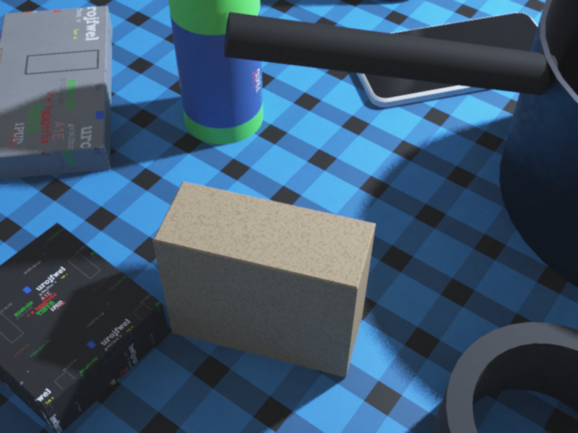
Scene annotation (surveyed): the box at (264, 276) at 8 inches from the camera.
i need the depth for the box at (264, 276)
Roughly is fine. 8 inches.
